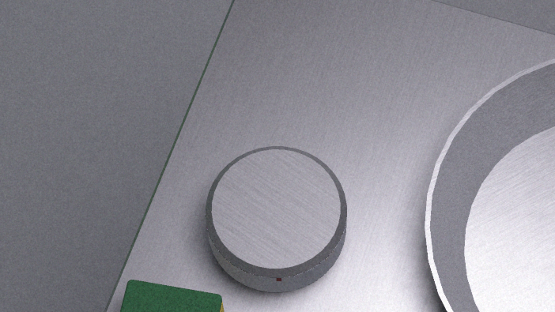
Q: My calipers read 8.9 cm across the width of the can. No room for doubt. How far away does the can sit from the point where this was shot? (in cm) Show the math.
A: Actual size ≈ 8.9 cm (from the question)
Endpoints: (205, 219), (346, 219)
Size in pixels = 346 - 205 = 141 px
Focal length ≈ 1450 px
Depth = focal length * actual size / size in pixels = 1450 * 8.9 / 141 = 91.5 cm
